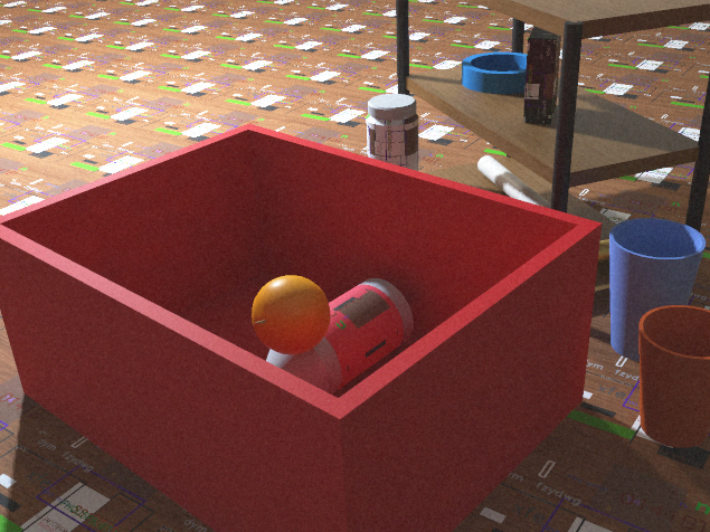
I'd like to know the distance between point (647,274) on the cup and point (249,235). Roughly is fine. Roughly 41 cm.
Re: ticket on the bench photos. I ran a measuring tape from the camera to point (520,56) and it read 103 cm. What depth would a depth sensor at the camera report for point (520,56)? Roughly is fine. The camera is 103 cm from point (520,56).
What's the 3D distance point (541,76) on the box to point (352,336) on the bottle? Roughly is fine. It comes to 35 cm.
